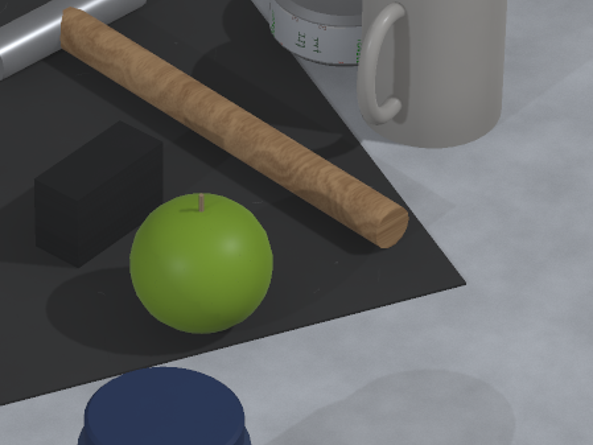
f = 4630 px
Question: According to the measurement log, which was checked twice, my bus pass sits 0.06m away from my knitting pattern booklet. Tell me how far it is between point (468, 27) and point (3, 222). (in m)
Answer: 0.28m

